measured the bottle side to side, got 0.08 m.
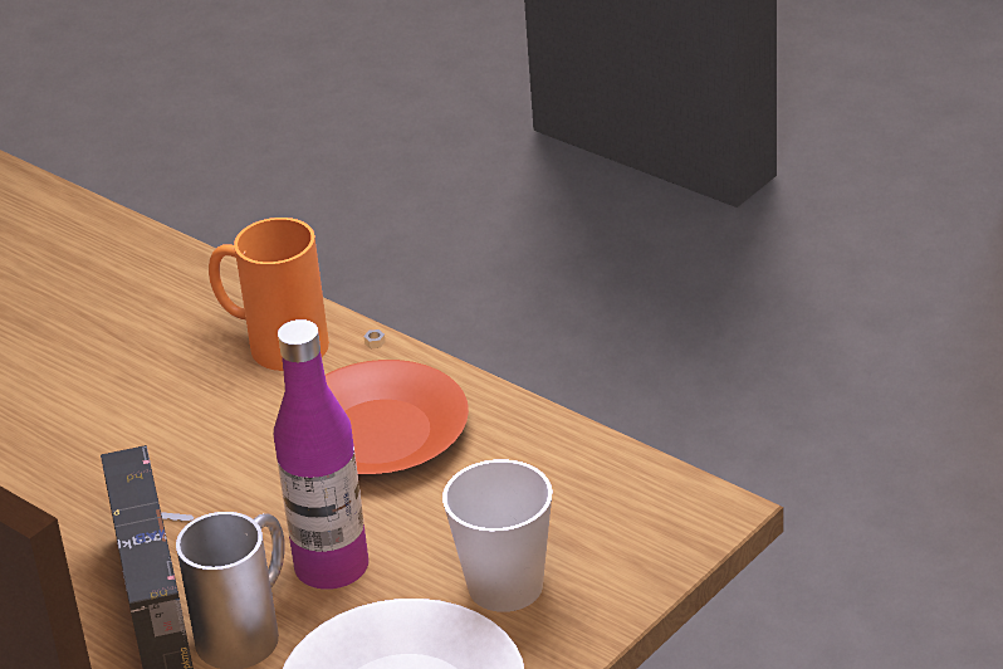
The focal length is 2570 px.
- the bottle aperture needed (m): 0.08
